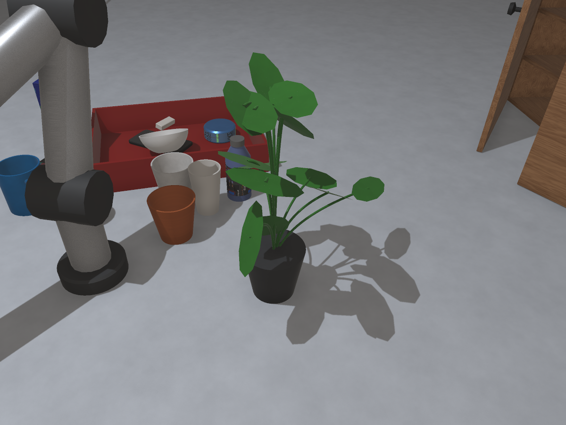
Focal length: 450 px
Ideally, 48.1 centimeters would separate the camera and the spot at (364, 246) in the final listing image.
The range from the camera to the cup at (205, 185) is 90.4 centimeters.
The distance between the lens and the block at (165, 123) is 117.6 centimeters.
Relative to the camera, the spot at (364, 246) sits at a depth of 89.3 centimeters.
